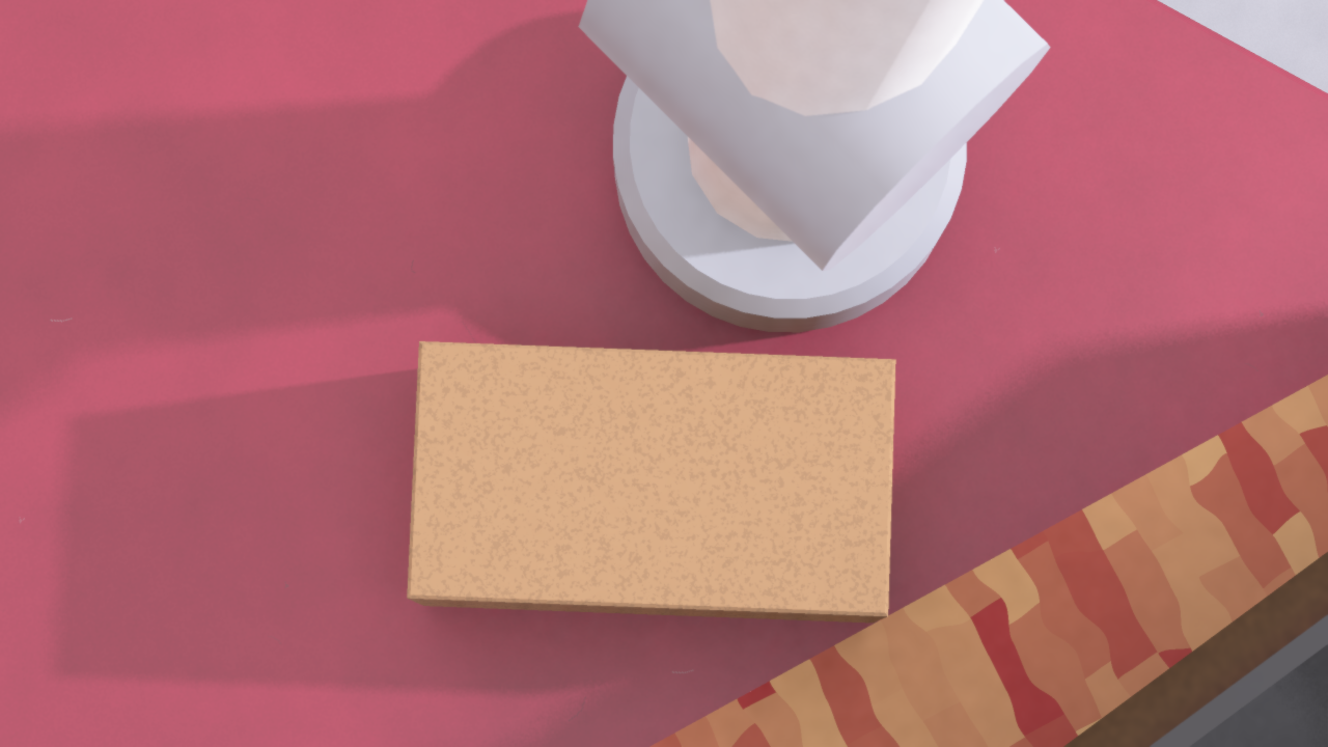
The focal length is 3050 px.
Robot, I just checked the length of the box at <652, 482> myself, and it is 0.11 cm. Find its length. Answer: Roughly 0.11 meters. The 0.11 cm figure must have the wrong number or unit.
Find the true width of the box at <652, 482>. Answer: 0.06 meters or so.
